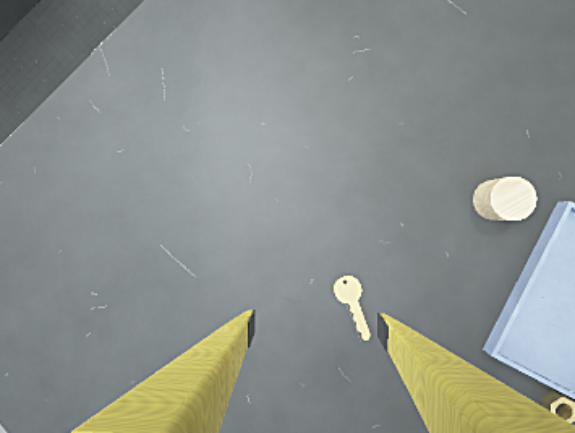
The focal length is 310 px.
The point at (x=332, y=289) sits 266 mm from the camera.
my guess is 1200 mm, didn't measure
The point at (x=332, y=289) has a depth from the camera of 266 mm.
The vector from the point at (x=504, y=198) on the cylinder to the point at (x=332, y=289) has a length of 148 mm.
